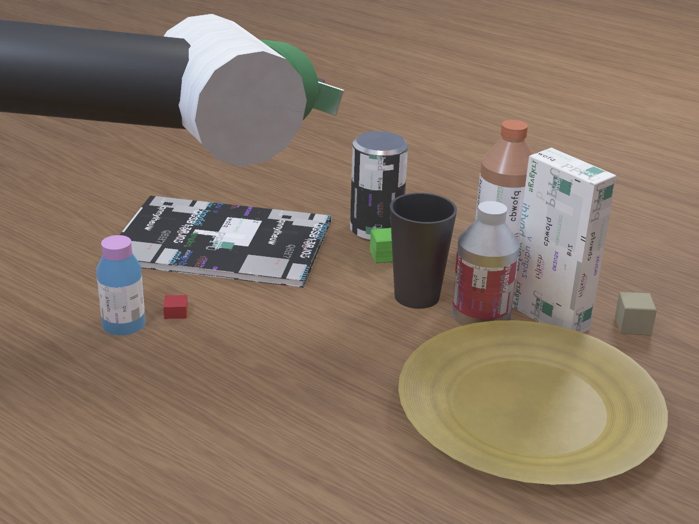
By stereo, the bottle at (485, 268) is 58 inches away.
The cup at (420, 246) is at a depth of 59 inches.
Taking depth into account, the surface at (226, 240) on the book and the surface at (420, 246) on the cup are 14 inches apart.
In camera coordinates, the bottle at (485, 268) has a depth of 58 inches.
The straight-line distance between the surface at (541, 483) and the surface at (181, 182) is 38 inches.
